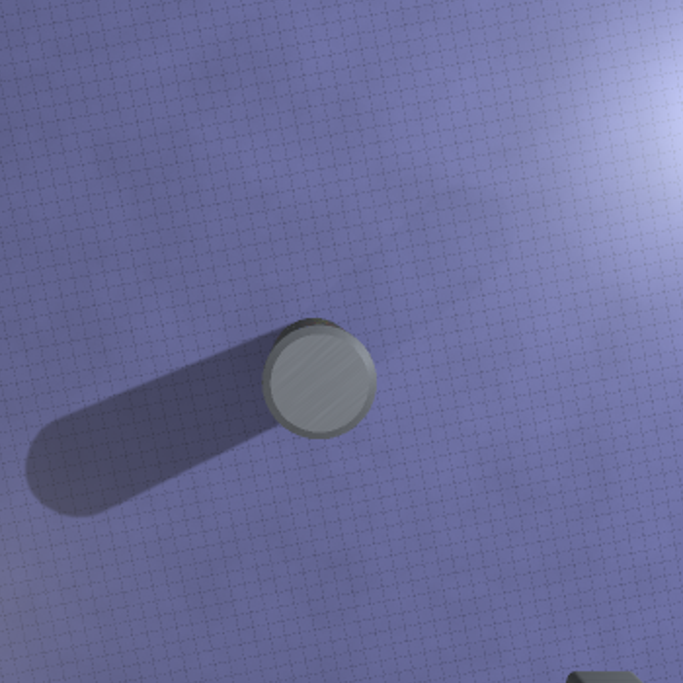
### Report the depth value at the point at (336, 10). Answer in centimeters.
49.7 cm.

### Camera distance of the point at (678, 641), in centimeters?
53.1 cm.

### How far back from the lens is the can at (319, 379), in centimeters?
37.4 cm.

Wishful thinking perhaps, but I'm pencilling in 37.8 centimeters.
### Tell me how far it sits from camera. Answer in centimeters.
37.4 cm.

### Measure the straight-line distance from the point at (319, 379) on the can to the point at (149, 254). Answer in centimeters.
17.9 cm.

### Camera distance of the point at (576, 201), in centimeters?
51.1 cm.

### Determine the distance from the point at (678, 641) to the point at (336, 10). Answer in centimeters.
45 cm.

